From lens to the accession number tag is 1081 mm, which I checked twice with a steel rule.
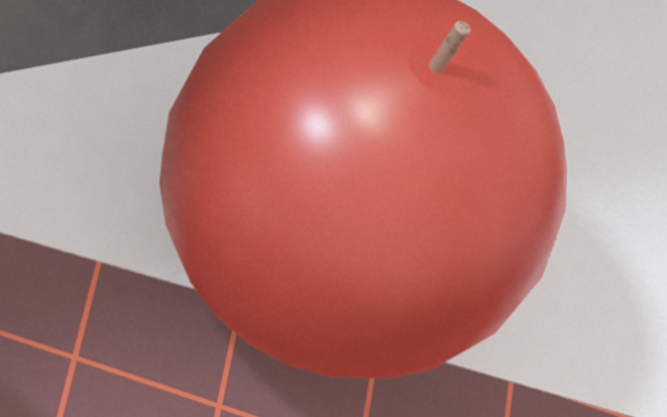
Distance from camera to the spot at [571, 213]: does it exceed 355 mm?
Yep

